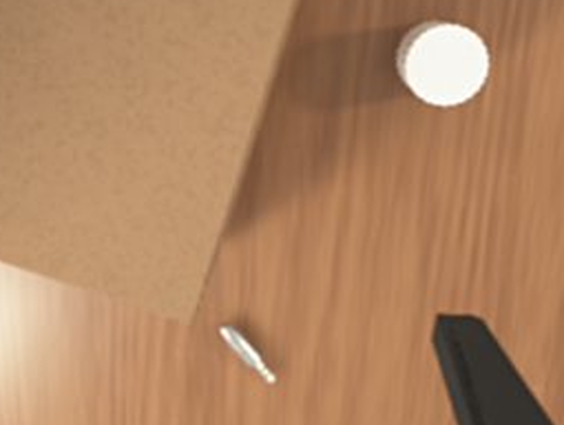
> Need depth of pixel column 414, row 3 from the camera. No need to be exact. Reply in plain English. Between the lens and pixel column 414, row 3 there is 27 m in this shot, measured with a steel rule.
About 27 cm, going by the photo. Is 27 m a typo?
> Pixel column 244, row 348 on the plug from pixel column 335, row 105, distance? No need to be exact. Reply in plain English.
~13 cm
